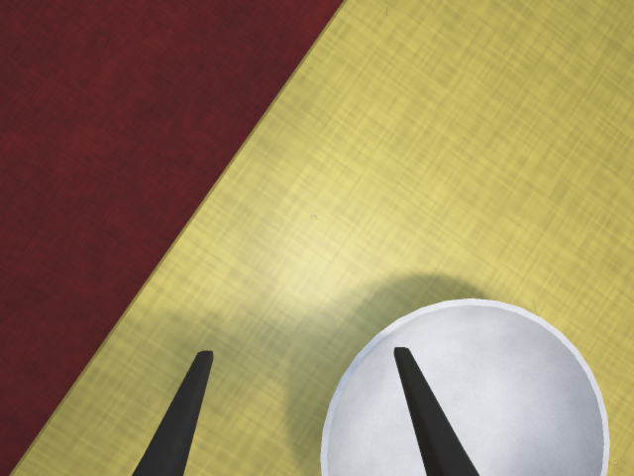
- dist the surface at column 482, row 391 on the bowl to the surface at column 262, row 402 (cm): 12
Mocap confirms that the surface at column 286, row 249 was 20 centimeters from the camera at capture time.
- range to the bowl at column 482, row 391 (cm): 21
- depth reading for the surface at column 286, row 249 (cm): 20
